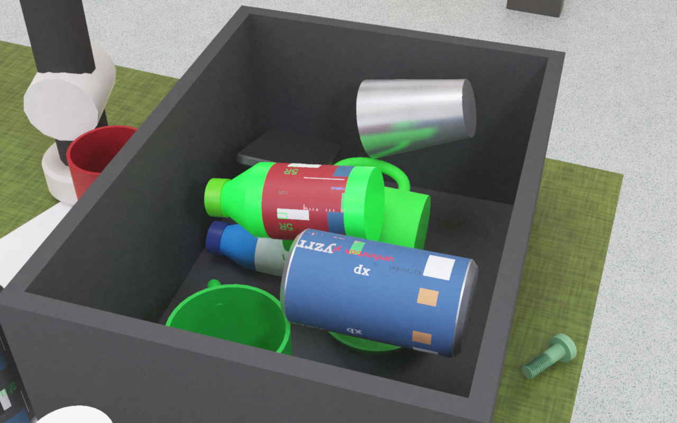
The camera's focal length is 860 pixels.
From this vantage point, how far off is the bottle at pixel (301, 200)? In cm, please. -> 62
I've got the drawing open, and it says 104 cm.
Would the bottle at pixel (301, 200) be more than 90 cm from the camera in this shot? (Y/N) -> Y.
